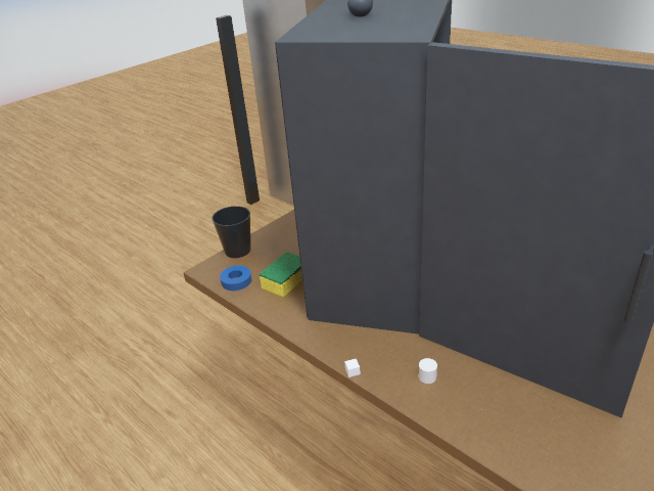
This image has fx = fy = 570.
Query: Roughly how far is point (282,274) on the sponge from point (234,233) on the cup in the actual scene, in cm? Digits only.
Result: 17.3
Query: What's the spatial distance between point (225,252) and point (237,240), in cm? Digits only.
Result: 5.8
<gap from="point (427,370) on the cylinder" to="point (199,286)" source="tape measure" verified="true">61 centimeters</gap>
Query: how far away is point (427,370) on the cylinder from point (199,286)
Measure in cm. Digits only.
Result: 61
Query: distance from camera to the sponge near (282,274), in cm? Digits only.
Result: 129.6
